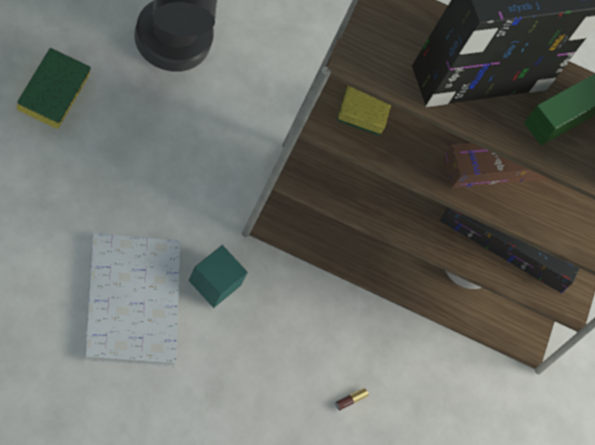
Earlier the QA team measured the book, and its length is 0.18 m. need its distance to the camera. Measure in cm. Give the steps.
Actual span = 18.0 cm, as given
Edges: (130, 362), (138, 237)
Span in the image = √((138 − 130)² + (362 − 237)²) = 125 px
Focal length ≈ 1450 px
Depth = focal length × actual span / span in the image = 1450 × 18.0 / 125 = 208.8 cm
